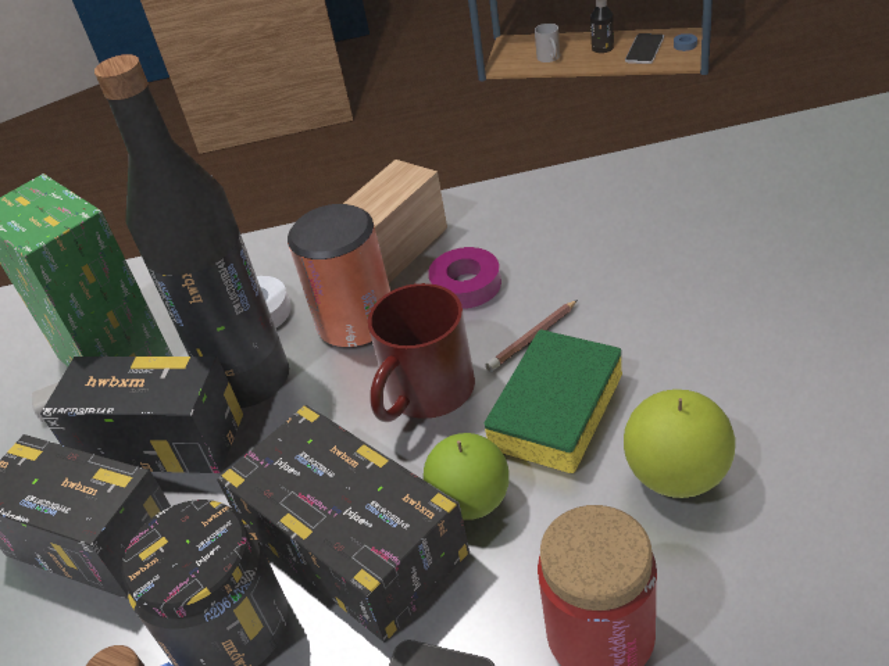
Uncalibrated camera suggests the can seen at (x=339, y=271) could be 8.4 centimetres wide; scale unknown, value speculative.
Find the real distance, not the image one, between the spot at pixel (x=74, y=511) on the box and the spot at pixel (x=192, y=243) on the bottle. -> Straight line: 20.6 centimetres.
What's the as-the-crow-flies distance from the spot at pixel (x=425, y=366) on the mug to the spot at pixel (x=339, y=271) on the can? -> 11.7 centimetres or so.
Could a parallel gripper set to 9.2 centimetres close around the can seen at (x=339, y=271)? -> Yes
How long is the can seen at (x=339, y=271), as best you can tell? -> I'd say 12.6 centimetres.
